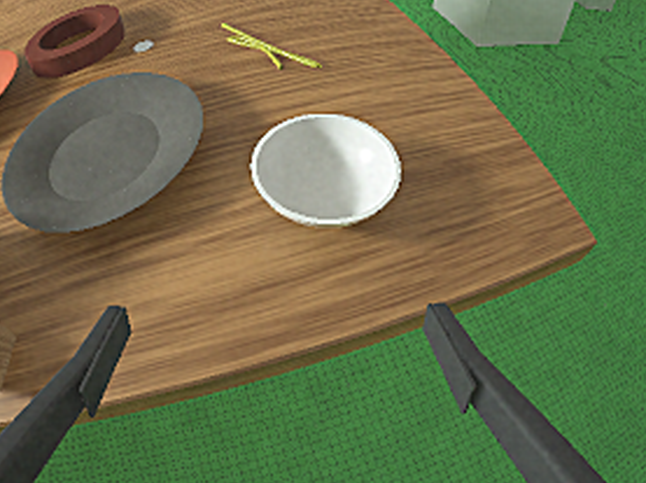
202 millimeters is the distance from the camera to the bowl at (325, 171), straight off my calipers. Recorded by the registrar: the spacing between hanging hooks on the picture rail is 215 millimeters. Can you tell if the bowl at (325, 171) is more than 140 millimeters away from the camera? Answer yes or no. Yes
